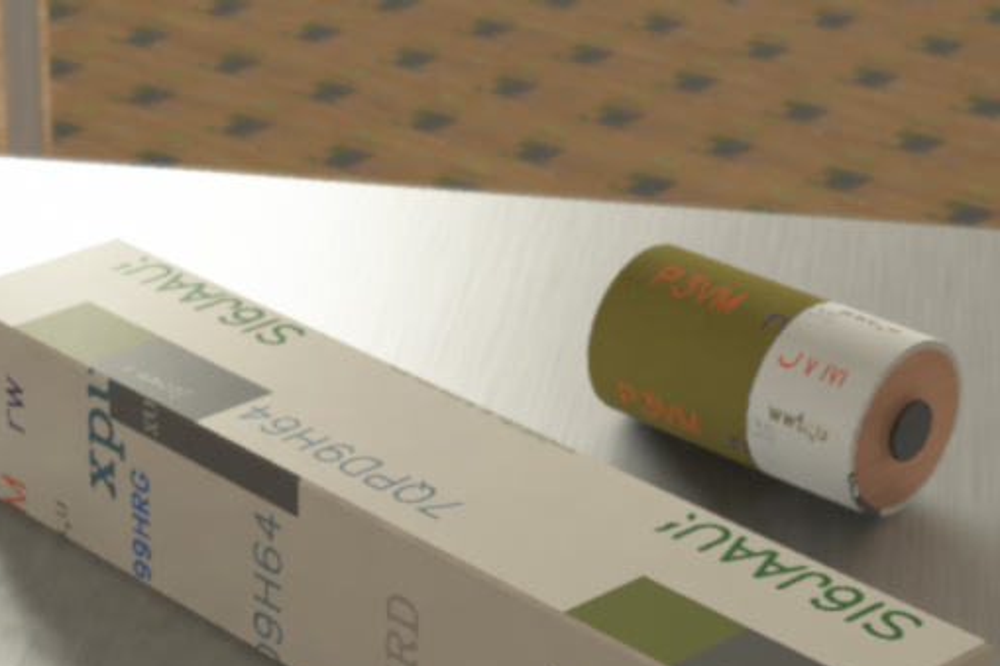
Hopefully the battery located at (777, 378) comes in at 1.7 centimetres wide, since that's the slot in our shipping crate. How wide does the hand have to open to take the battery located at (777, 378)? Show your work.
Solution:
Depth ~ 54.5 cm
Endpoints: (743, 460), (804, 292)
Size in the image = sqrt((804 - 743)**2 + (460 - 292)**2) = 179 px
Focal length ~ 3040 px
Actual size = depth * size in the image / focal length = 54.5 * 179 / 3040 = 3.2 cm
